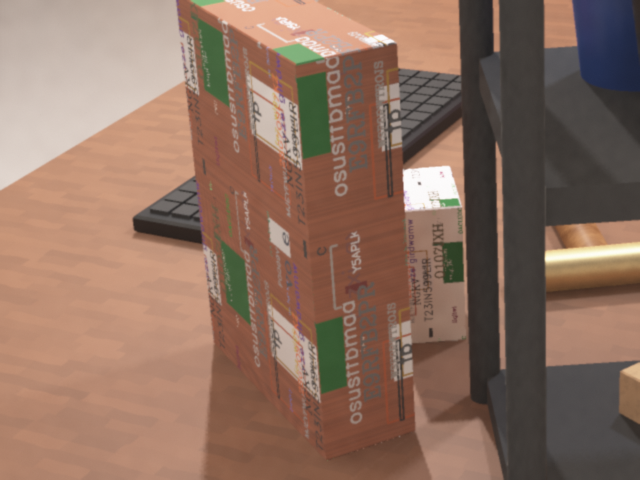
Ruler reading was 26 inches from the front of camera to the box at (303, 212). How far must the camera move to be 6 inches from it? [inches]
20 inches
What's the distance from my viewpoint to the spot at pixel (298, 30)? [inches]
26 inches
